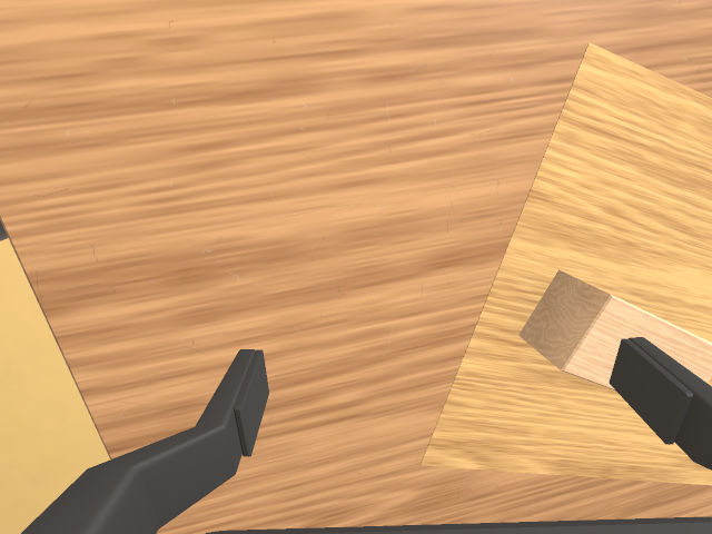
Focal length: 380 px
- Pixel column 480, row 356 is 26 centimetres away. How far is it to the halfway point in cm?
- That would be 13 cm.
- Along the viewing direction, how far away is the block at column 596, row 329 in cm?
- The camera is 21.4 cm from the block at column 596, row 329.
